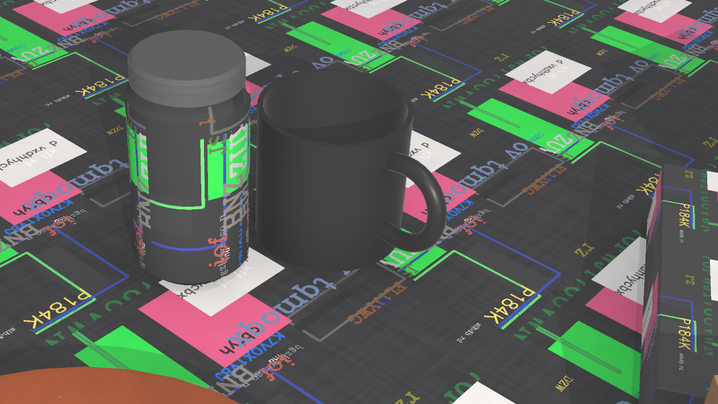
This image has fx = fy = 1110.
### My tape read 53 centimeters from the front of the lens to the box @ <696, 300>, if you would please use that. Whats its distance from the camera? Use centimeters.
53 centimetres

